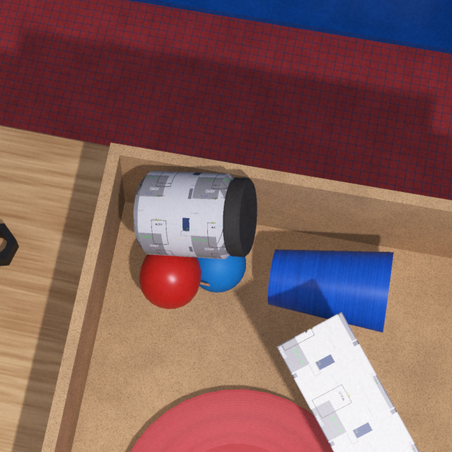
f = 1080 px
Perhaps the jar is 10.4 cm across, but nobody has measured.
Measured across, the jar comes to 7.5 cm.
